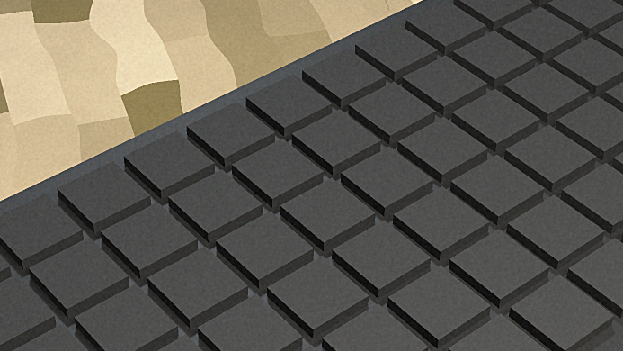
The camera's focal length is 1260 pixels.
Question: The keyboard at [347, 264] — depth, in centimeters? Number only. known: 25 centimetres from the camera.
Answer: 25

